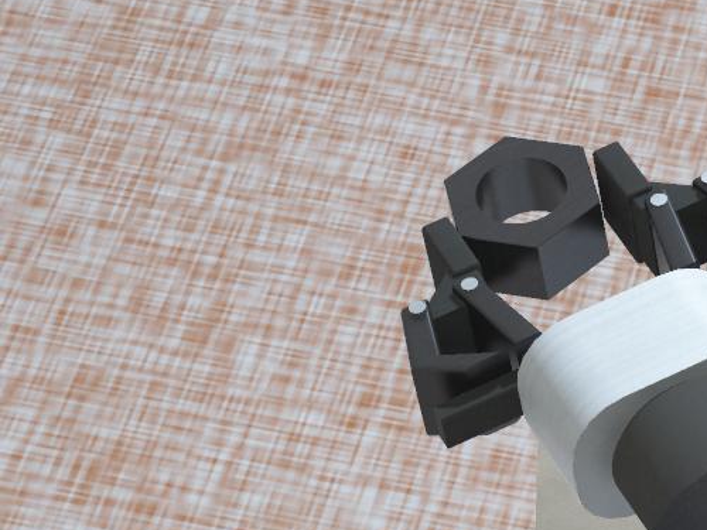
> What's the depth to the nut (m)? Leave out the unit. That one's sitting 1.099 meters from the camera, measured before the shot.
1.099
